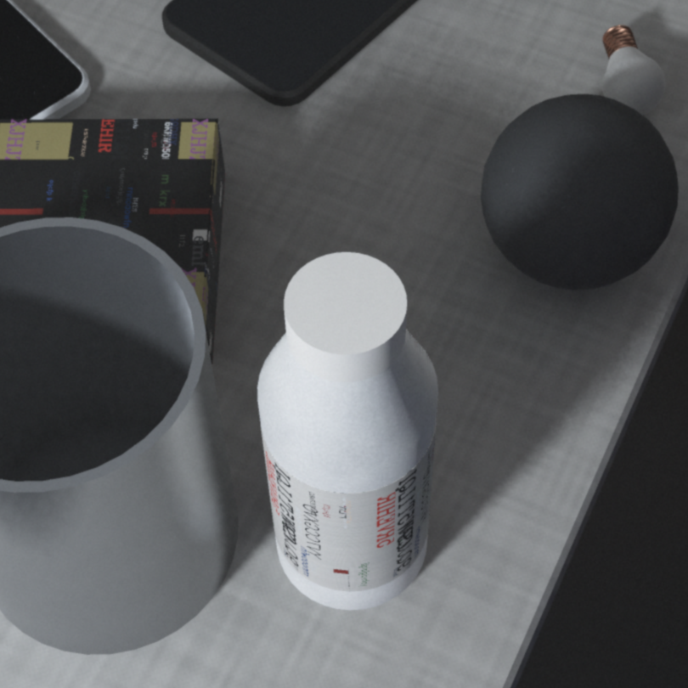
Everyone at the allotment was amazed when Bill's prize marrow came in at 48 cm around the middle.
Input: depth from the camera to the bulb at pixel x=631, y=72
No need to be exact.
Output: 55 cm.
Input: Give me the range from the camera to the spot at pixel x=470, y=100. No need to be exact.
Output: 58 cm.
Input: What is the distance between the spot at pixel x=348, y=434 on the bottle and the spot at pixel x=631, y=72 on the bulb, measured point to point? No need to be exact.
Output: 24 cm.
